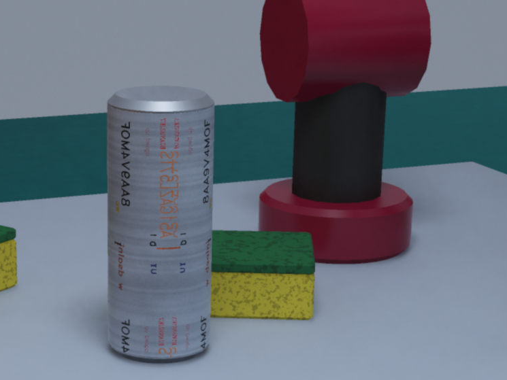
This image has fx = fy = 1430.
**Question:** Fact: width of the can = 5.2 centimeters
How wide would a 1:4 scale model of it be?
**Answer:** 1.3 centimeters

